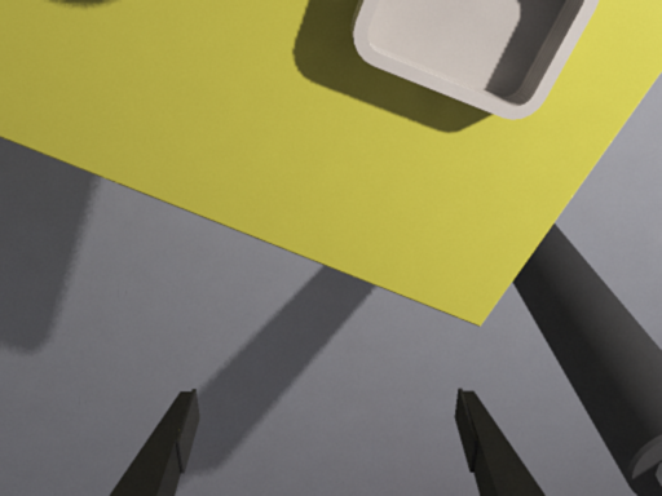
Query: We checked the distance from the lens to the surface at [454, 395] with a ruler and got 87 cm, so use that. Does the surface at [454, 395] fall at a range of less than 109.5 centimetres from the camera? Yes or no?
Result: yes
